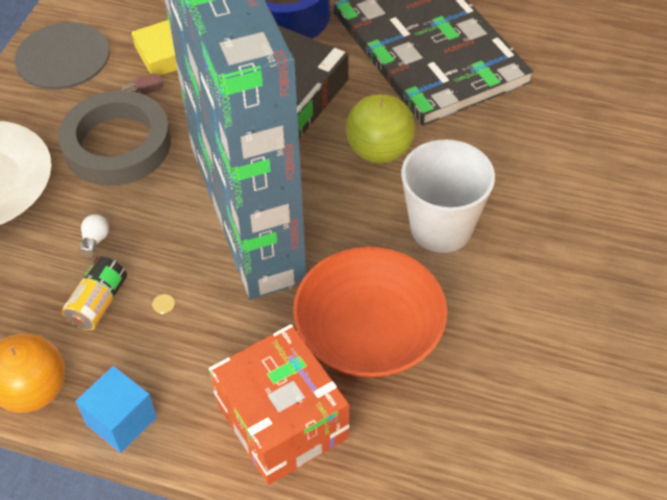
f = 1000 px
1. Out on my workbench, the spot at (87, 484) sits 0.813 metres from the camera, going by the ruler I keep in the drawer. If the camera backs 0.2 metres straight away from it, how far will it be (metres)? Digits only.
1.013
